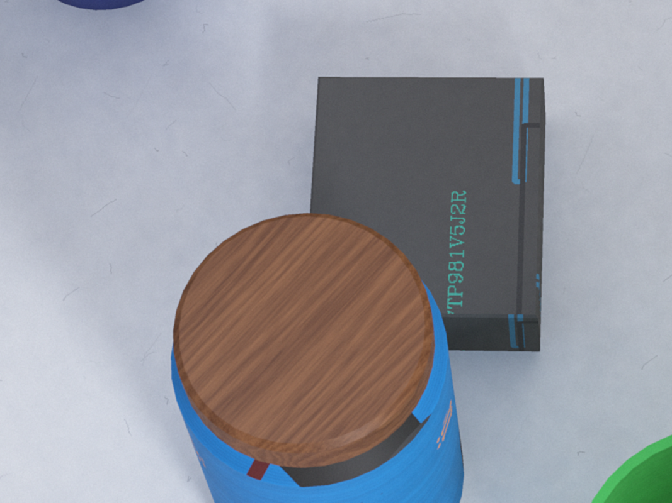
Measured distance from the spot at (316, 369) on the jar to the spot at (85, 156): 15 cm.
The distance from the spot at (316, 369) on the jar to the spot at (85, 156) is 15 cm.
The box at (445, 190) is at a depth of 69 cm.
